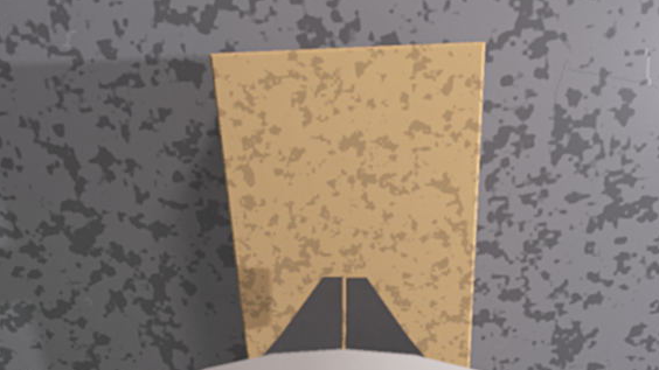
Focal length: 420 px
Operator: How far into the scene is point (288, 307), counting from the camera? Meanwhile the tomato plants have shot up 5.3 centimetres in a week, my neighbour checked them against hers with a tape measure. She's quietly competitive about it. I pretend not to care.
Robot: 12 centimetres
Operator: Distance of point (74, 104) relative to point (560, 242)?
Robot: 18.3 centimetres
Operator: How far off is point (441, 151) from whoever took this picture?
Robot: 10.5 centimetres
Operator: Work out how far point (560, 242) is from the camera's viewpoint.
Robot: 15.4 centimetres
